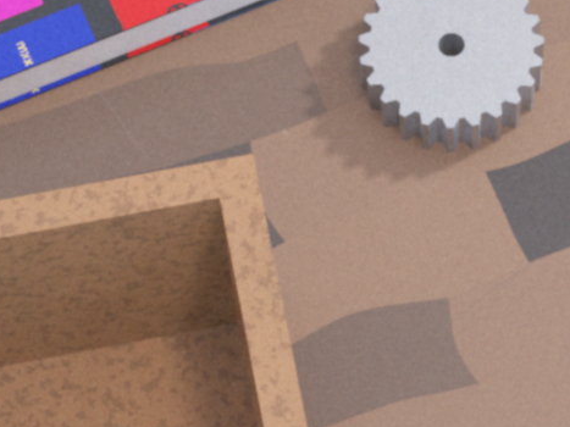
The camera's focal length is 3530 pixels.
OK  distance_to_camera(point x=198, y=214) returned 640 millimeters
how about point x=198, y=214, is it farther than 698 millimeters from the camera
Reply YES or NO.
NO
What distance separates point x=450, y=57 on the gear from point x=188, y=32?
It comes to 56 millimeters.
